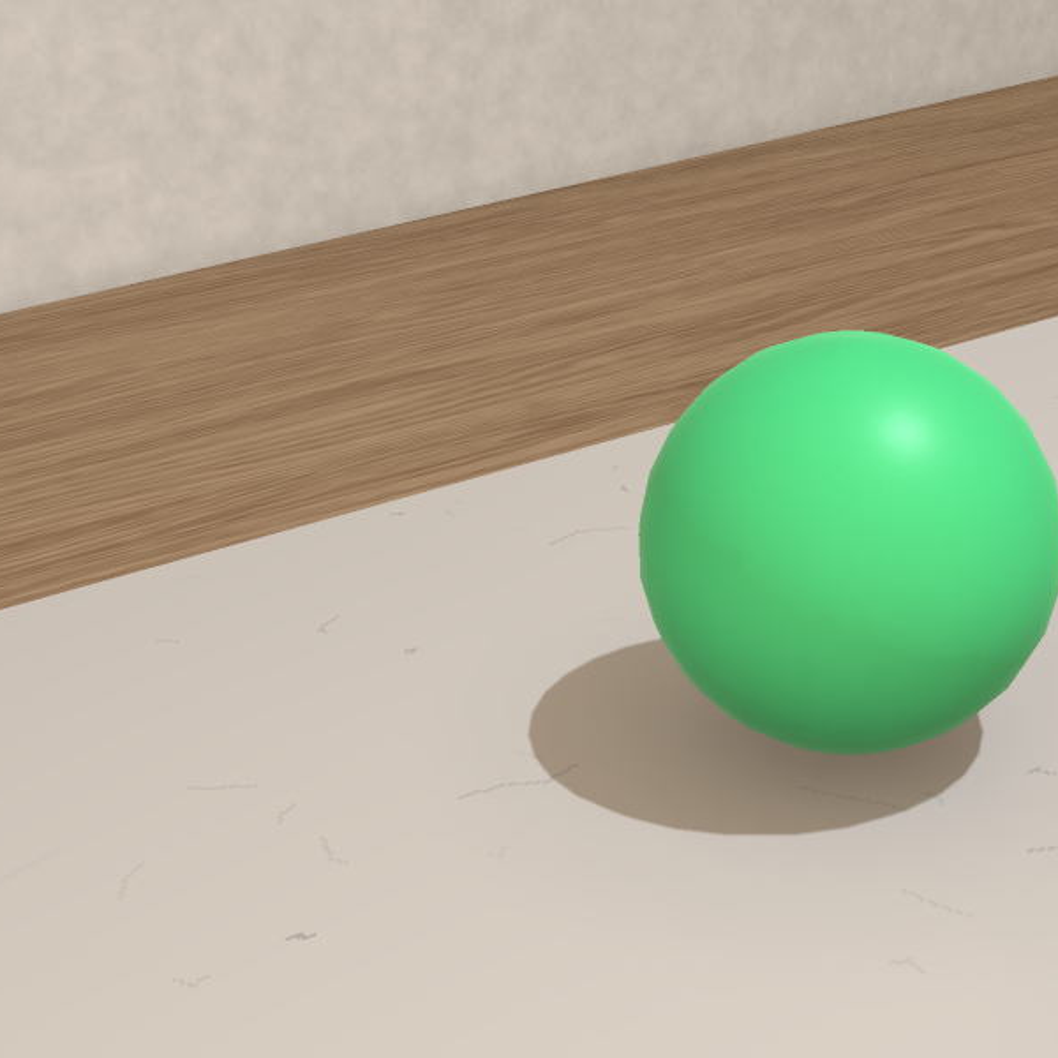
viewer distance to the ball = 225mm
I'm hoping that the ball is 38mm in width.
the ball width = 54mm
